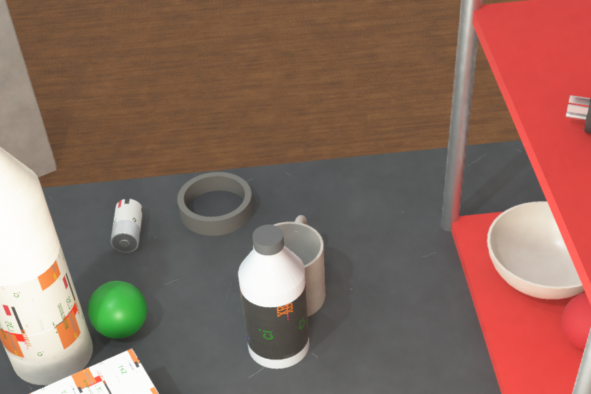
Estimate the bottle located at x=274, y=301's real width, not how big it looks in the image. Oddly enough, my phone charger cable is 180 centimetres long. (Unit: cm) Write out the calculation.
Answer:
Depth ≈ 94.7 cm
Opposite edges: (241, 298), (305, 294)
Size in the image = √((305 − 241)² + (298 − 294)²) = 64 px
Focal length ≈ 940 px
Actual size = depth × size in the image / focal length = 94.7 × 64 / 940 = 6.4 cm
